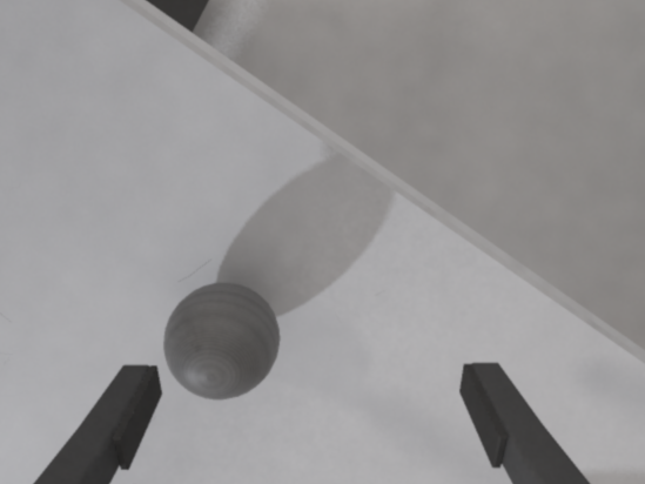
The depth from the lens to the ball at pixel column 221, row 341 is 14.2 cm.
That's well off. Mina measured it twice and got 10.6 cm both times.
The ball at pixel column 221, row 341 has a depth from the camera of 10.6 cm.
